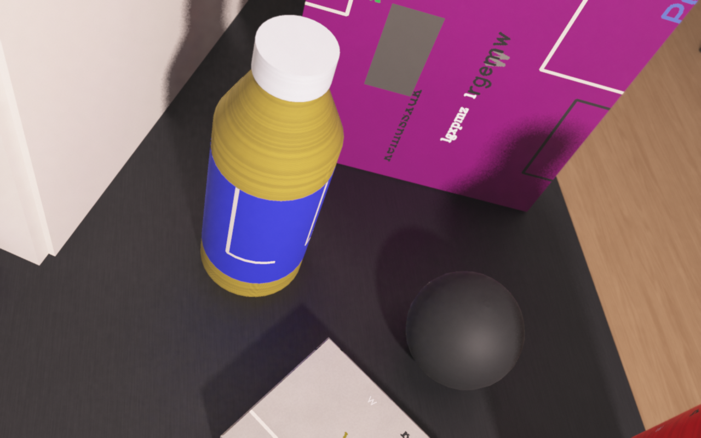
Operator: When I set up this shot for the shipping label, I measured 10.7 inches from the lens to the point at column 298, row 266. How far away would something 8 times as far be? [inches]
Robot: 85.6 inches
